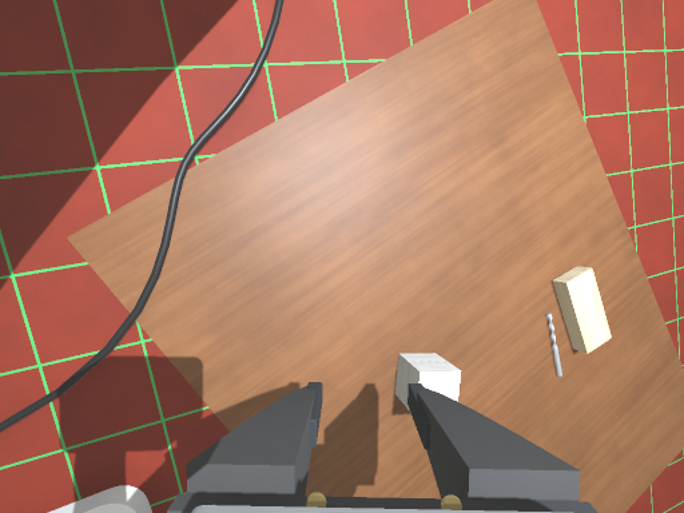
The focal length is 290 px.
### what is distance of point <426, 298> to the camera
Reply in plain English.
About 19.6 cm from the camera.

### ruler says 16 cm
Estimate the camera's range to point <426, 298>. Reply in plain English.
Depth: 16 cm.

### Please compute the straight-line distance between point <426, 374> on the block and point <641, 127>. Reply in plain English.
22.3 cm

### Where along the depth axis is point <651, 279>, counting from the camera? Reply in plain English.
Depth: 20.5 cm.

